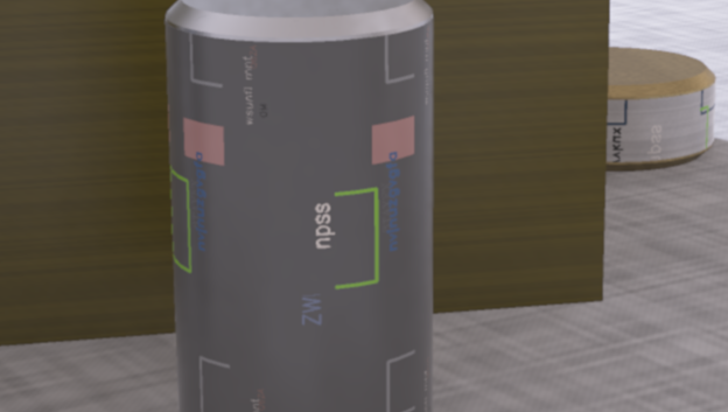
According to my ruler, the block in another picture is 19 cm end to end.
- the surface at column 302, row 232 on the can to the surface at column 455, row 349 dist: 14.3 cm
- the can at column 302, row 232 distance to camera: 49.7 cm
